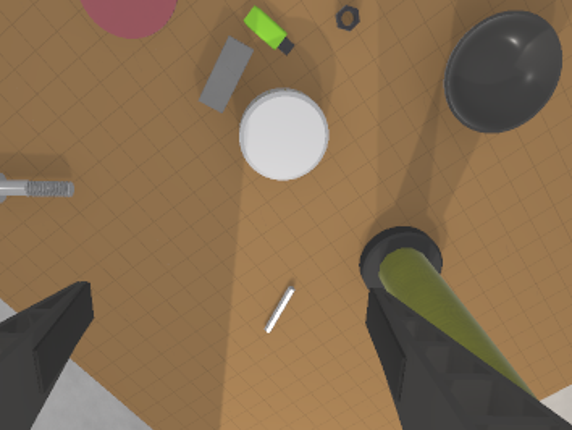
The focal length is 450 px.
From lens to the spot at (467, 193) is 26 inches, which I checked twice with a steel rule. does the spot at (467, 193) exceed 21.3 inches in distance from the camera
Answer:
Yep
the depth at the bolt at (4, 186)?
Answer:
22.2 inches
